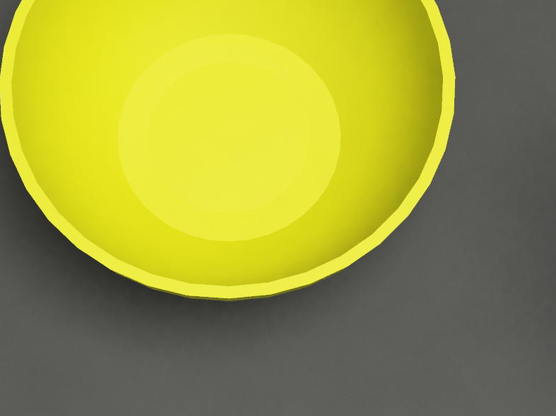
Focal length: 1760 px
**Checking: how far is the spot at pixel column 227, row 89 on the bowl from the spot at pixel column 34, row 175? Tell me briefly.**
Just about 7 centimetres.

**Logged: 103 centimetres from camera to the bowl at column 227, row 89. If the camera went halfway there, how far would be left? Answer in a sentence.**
Going by the figure you gave, it's 51.5 centimetres.

